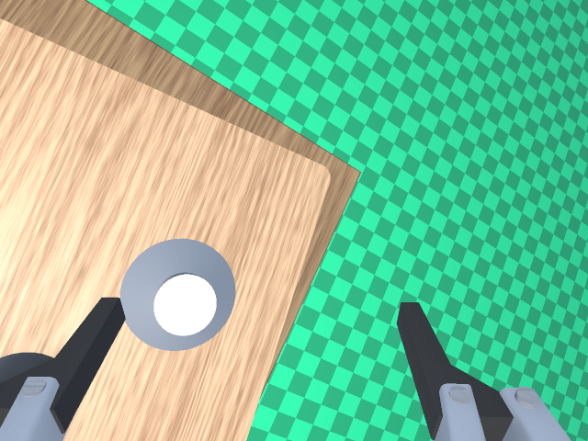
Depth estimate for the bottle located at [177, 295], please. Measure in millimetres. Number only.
189
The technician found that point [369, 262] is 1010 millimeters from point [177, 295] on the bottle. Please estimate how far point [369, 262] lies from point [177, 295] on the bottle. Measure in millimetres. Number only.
1010
